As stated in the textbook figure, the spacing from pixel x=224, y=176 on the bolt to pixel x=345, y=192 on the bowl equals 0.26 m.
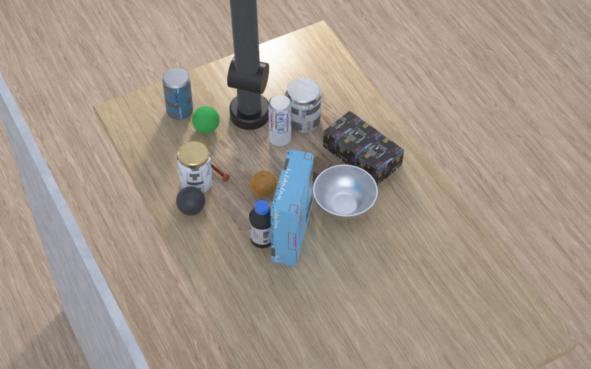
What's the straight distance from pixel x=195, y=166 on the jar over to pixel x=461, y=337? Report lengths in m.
Around 0.64 m
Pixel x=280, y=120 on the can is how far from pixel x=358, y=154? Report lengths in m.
Around 0.18 m
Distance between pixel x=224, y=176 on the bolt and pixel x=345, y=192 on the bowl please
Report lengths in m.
0.26 m
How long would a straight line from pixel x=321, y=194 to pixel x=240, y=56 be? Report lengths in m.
Around 0.34 m
